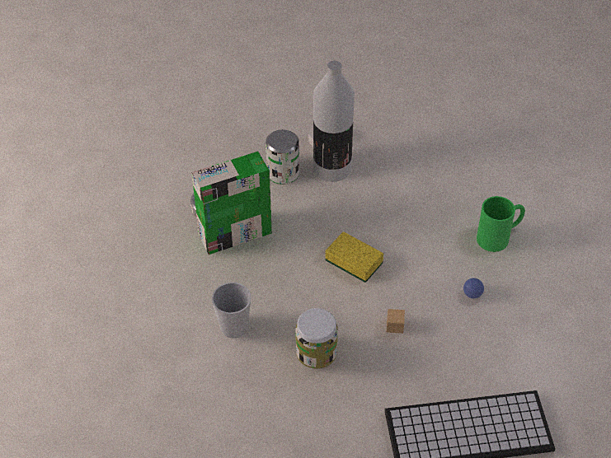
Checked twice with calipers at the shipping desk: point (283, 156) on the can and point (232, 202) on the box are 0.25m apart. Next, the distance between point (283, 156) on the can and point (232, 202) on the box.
0.25m
